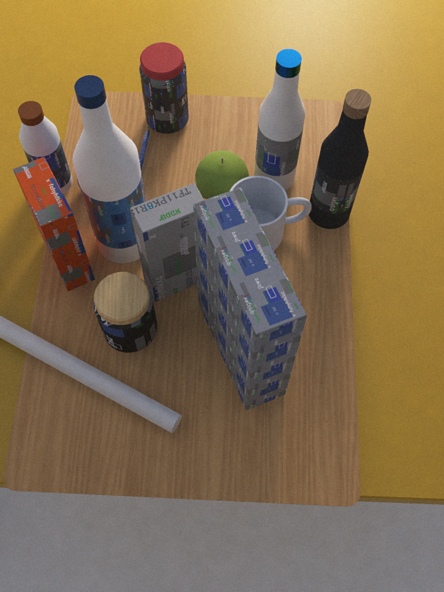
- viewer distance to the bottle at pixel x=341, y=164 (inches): 33.8
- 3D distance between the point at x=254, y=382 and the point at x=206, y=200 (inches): 8.3
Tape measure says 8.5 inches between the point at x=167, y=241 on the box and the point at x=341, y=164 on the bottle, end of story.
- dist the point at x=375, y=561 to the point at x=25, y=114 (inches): 47.7
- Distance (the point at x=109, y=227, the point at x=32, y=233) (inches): 5.9
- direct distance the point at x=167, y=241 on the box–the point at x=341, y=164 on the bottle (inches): 8.5
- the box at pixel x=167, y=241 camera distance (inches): 29.4
